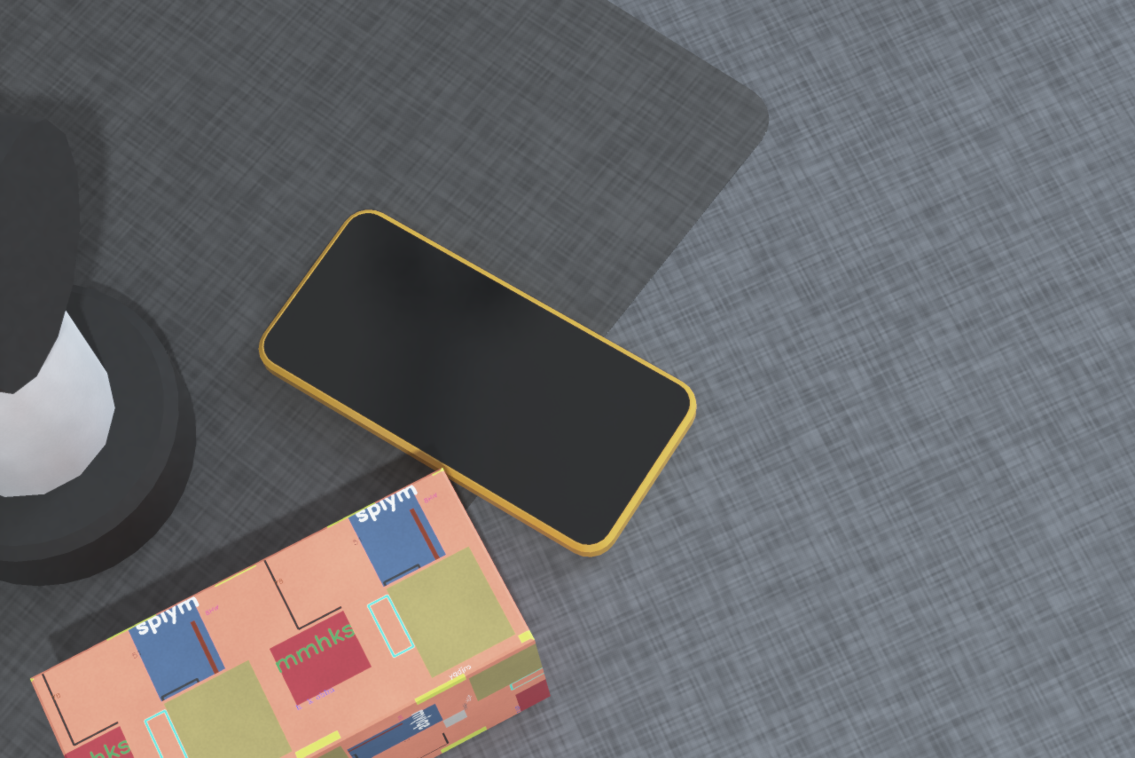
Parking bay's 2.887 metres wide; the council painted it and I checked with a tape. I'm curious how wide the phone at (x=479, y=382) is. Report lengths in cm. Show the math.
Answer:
Depth ≈ 77.4 cm
Edges: (426, 465), (527, 295)
Size in the image = √((527 - 426)² + (465 - 295)²) = 198 px
Focal length ≈ 2290 px
Real size = depth × size in the image / focal length = 77.4 × 198 / 2290 = 6.7 cm
